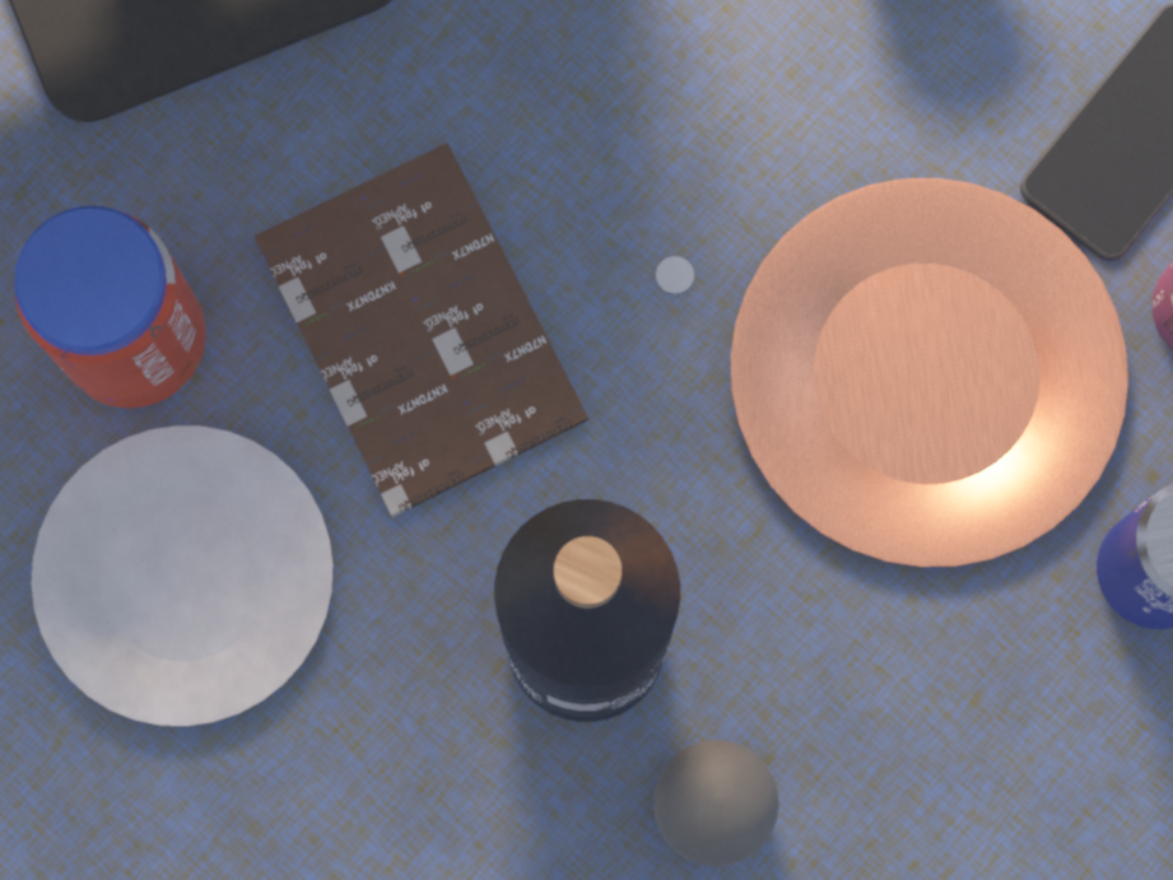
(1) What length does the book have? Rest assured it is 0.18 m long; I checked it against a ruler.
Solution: 0.18 m
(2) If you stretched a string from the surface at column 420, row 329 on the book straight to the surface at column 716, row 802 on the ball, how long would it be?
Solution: 0.32 m
